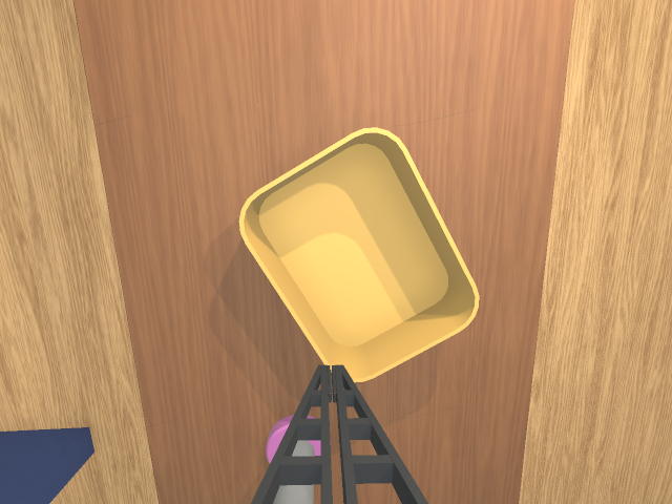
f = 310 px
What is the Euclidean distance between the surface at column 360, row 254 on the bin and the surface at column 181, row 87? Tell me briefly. Around 28.3 centimetres.
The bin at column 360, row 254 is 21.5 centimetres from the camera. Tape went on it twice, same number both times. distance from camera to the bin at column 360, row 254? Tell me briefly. 21.5 centimetres.
